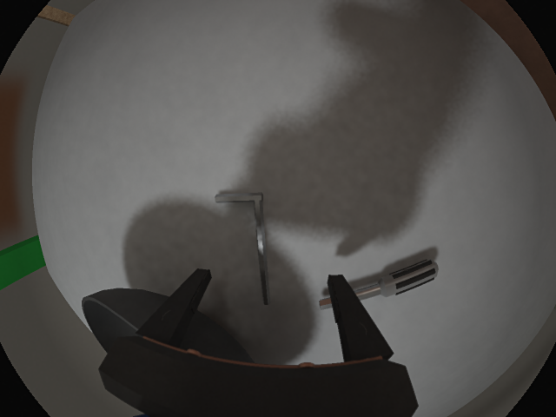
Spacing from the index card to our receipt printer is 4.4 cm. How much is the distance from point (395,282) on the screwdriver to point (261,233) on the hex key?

9.2 cm

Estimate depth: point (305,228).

11.5 cm

